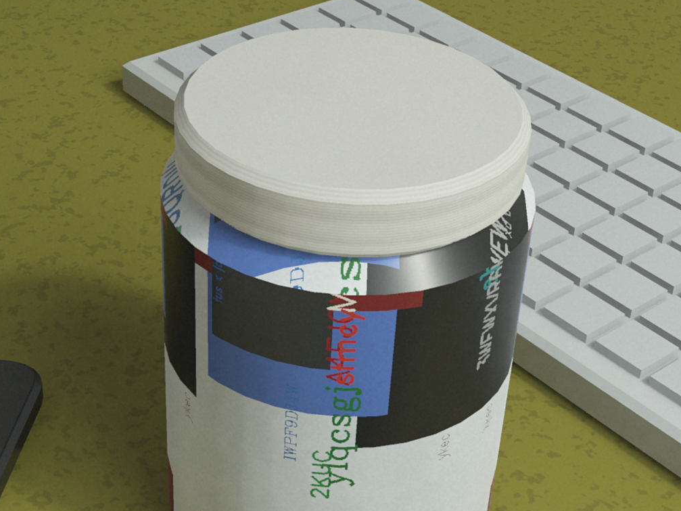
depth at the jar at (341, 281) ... 0.258m
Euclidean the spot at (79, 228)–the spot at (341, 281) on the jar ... 0.198m
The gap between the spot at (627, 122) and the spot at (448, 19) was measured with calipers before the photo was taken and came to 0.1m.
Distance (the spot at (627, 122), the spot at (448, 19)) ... 0.1m
